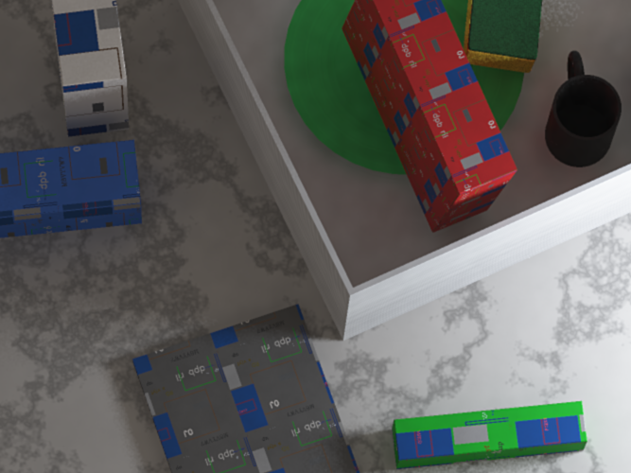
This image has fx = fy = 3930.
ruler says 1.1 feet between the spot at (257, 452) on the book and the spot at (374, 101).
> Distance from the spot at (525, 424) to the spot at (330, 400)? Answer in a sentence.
I get 0.6 feet.
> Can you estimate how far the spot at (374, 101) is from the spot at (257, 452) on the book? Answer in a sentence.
No need to estimate: it's 1.1 feet.
